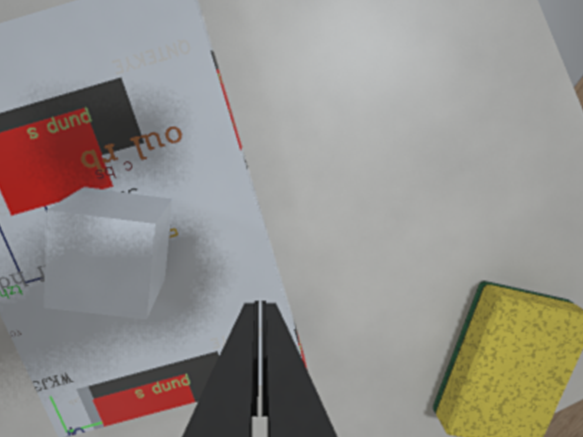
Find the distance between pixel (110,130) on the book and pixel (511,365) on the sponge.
10.8 in
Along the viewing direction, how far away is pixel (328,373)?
12.6 in
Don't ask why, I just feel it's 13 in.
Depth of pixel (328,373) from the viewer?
12.6 in
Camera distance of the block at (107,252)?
8.5 in
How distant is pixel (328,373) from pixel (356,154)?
5.8 in
